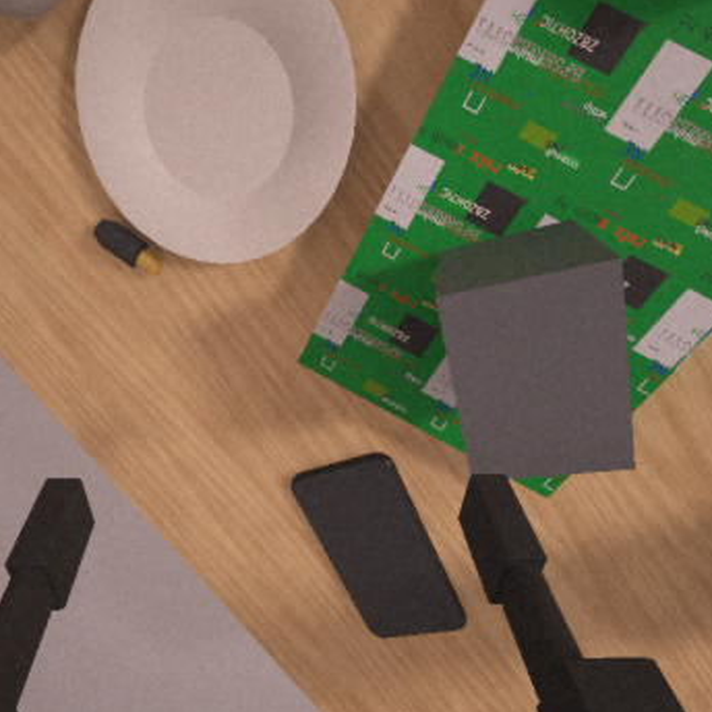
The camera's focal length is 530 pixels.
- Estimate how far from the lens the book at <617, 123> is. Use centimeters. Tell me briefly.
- Somewhere near 22.1 centimetres.
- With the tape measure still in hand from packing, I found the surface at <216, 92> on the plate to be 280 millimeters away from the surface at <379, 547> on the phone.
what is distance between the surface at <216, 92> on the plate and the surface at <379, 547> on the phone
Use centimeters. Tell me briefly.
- From what you told me, 28 centimetres.
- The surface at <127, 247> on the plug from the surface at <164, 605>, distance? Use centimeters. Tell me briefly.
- It comes to 153.4 centimetres.
